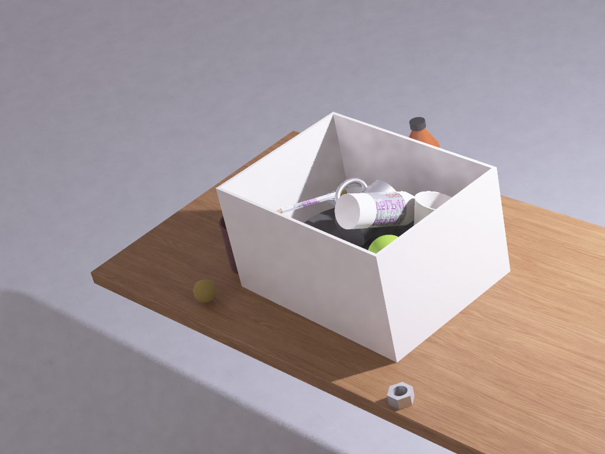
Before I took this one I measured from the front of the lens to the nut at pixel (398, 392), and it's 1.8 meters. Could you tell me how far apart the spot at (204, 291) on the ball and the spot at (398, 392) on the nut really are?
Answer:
approximately 0.38 meters
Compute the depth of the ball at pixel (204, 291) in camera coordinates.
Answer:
approximately 2.03 meters
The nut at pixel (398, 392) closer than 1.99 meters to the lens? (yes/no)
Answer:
yes
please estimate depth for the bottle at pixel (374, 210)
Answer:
approximately 1.87 meters
